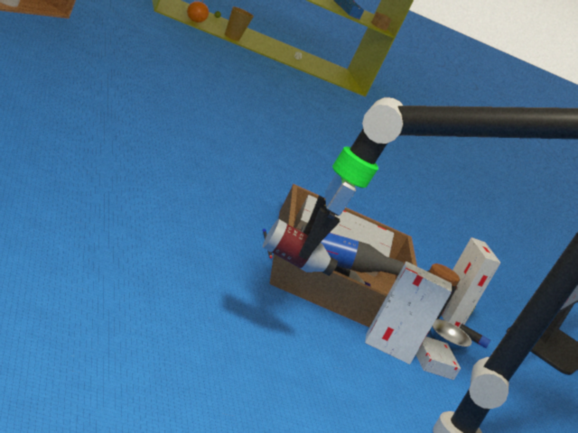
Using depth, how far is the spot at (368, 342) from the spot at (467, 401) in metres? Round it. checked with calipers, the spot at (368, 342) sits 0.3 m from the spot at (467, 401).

0.3 m

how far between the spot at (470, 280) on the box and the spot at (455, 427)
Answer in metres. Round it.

0.5 m

